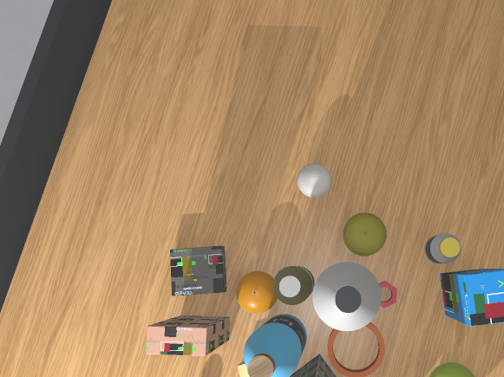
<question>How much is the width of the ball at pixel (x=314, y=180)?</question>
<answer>Approx. 54mm</answer>
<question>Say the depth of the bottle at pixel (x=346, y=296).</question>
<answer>Approx. 658mm</answer>
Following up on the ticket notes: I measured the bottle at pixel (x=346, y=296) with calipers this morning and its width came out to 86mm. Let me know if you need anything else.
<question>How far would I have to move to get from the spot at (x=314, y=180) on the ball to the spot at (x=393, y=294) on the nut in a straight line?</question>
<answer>Approx. 227mm</answer>
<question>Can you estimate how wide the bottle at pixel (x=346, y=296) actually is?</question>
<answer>86mm</answer>
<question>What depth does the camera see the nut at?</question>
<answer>Approx. 944mm</answer>
